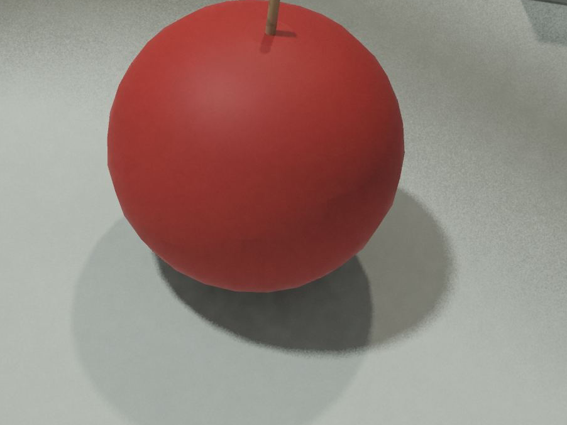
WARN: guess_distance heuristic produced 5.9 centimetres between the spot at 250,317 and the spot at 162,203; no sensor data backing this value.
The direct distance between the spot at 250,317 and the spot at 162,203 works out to 4.9 centimetres.
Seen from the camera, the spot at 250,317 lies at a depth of 26.3 centimetres.
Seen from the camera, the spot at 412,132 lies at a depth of 32.9 centimetres.
